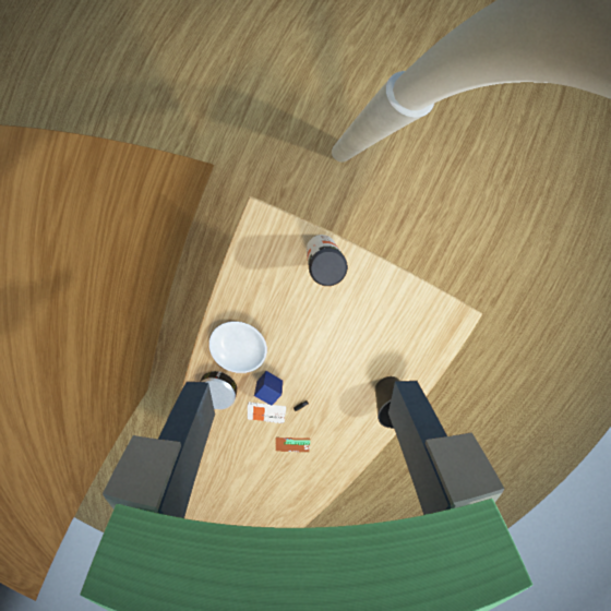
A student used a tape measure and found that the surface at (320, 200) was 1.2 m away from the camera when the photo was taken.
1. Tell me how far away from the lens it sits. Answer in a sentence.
You said it's 1.2 m.
